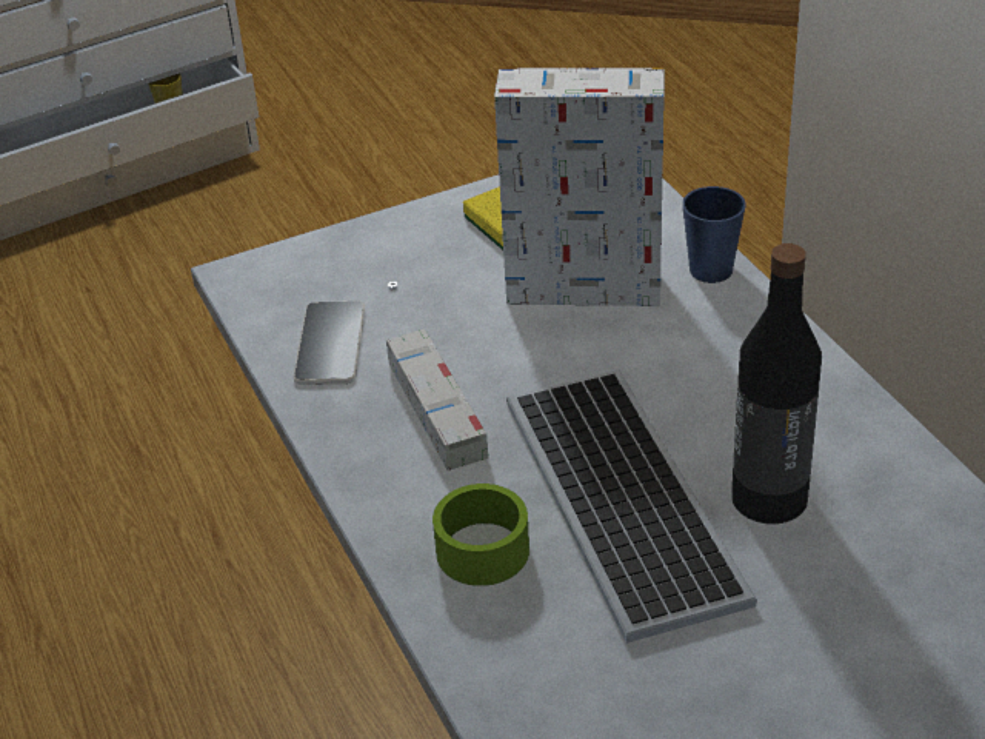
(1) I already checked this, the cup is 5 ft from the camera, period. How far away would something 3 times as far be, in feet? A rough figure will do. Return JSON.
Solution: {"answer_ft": 15}
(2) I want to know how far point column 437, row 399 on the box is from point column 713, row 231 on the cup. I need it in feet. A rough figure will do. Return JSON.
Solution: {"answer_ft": 1}
